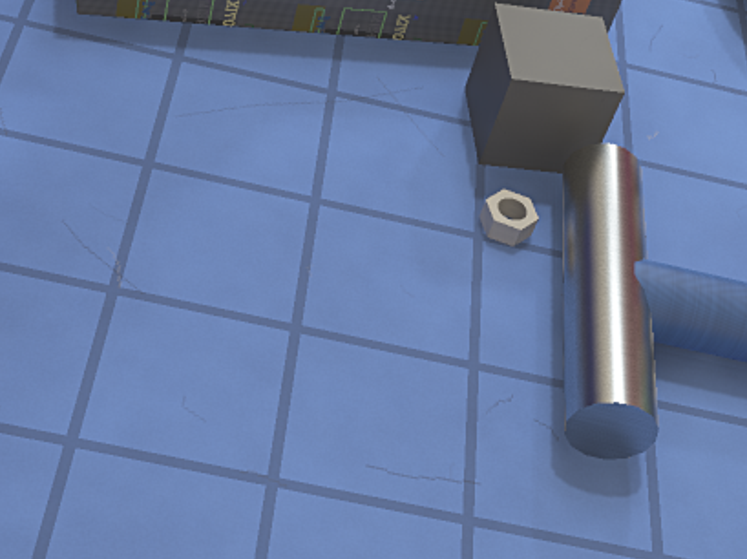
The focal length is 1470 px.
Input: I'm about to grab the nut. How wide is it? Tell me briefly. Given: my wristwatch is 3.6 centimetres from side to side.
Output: roughly 1.8 centimetres
